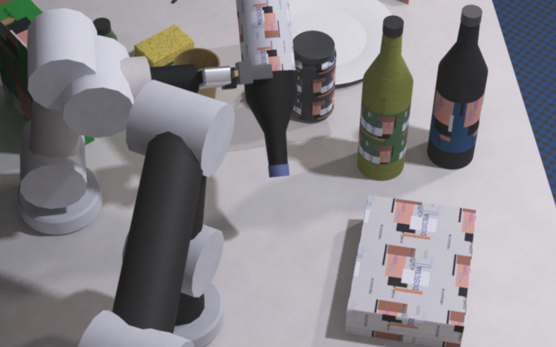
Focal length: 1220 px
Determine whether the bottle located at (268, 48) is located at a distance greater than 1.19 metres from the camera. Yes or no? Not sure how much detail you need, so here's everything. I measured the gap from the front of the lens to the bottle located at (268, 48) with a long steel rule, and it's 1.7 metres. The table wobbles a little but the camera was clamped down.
Yes.
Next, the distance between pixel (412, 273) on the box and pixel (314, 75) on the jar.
0.38 metres.
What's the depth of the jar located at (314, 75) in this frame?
1.91 metres.
